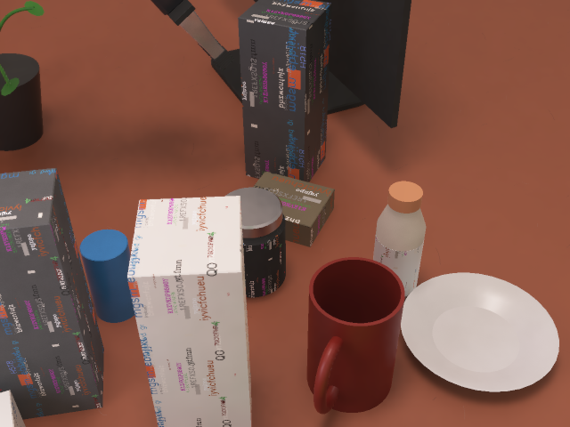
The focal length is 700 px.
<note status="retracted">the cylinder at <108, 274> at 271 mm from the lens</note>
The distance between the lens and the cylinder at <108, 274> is 630 mm.
